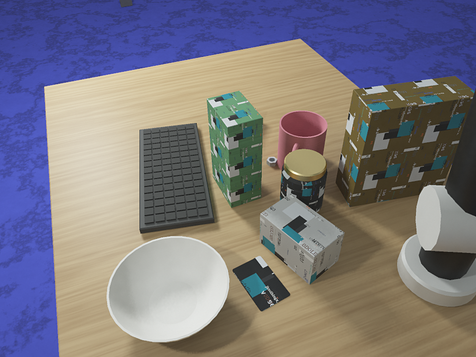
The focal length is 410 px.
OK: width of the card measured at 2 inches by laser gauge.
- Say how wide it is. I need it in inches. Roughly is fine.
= 2
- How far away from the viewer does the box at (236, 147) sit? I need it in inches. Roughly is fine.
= 26
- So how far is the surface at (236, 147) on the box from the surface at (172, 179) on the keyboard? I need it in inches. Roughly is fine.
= 7
